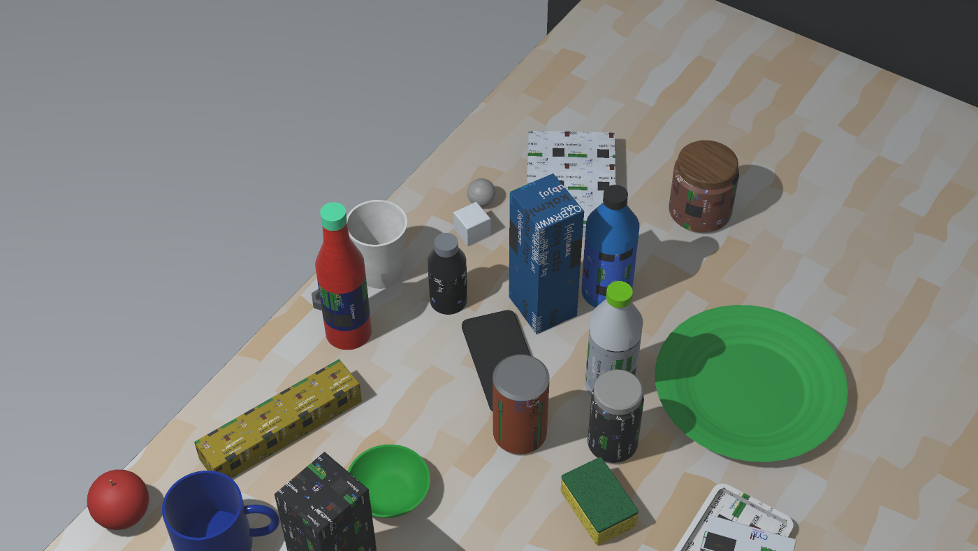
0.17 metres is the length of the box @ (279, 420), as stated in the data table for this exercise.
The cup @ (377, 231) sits 1.55 metres from the camera.
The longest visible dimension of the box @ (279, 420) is 0.17 metres.
